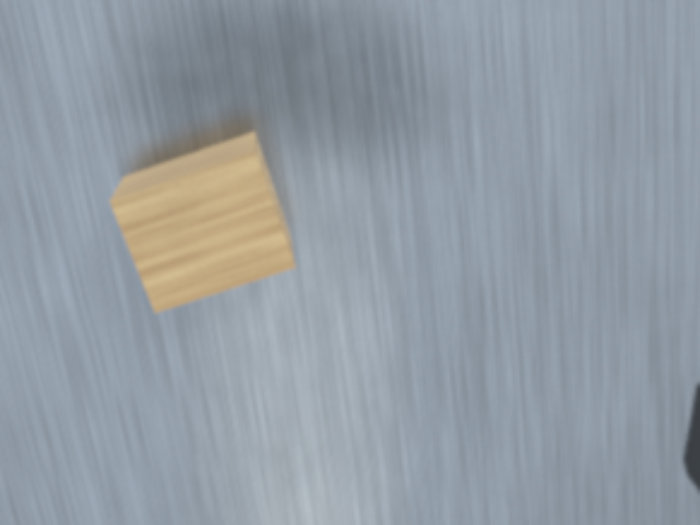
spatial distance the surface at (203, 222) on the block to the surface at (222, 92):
3 centimetres
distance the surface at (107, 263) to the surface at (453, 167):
9 centimetres
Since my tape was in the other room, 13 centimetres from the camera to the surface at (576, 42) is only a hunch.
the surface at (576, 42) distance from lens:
22 centimetres
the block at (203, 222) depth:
20 centimetres
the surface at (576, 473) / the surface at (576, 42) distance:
12 centimetres
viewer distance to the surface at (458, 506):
26 centimetres
